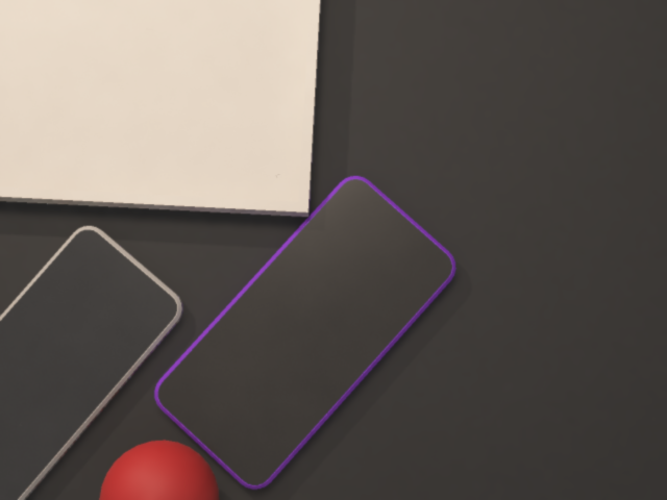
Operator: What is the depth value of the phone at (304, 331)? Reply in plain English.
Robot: Relative to the camera, the phone at (304, 331) sits at a depth of 50.5 centimeters.
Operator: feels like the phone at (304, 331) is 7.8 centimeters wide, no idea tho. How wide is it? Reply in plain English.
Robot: Measured across, the phone at (304, 331) comes to 7.6 centimeters.
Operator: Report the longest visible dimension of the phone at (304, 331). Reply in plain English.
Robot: The overall length of the phone at (304, 331) works out to 15.7 centimeters.
